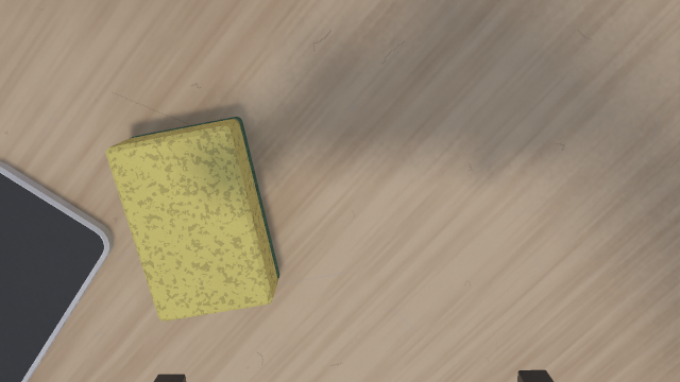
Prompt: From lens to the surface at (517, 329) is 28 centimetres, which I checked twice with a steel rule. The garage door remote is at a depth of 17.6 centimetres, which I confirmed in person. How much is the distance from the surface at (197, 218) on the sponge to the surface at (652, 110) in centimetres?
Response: Straight line: 21.5 centimetres.

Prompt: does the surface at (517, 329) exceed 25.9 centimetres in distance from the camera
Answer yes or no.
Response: Yes.

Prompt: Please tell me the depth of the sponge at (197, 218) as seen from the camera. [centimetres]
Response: It's 23.5 centimetres away.

